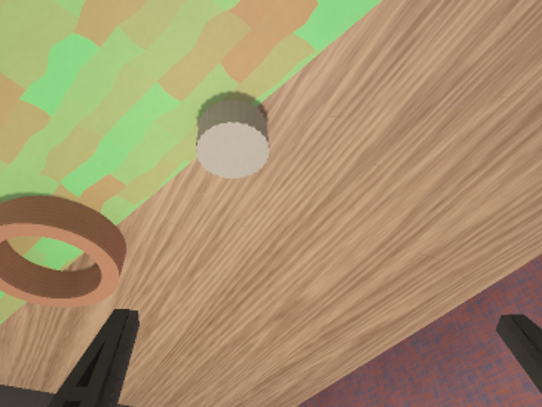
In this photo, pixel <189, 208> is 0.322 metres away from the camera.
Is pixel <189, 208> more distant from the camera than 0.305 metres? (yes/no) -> yes
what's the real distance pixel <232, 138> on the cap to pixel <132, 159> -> 0.086 metres
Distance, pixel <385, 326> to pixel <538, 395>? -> 0.153 metres
